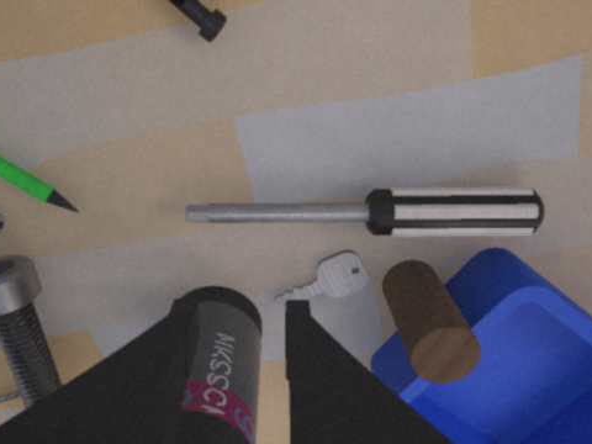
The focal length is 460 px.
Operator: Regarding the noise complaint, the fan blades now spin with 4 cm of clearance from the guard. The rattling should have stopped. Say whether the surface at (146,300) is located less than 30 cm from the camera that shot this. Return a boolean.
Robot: true
